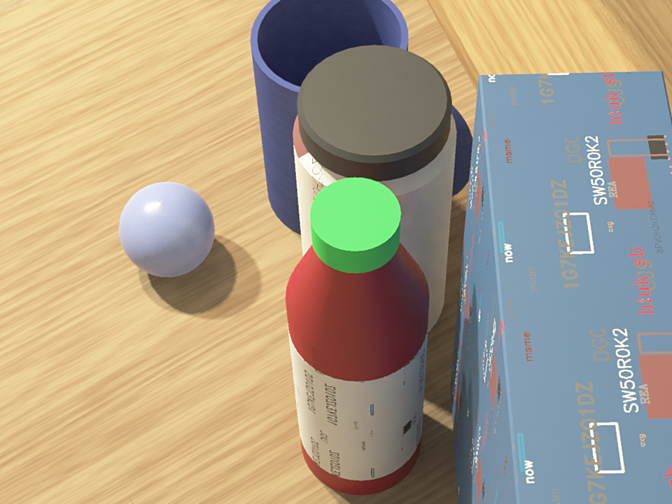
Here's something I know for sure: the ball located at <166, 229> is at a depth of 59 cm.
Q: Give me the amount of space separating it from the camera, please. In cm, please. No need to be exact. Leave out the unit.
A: 59
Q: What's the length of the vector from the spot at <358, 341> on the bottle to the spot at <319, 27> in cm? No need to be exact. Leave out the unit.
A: 20
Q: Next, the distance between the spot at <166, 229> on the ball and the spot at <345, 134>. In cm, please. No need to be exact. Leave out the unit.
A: 13
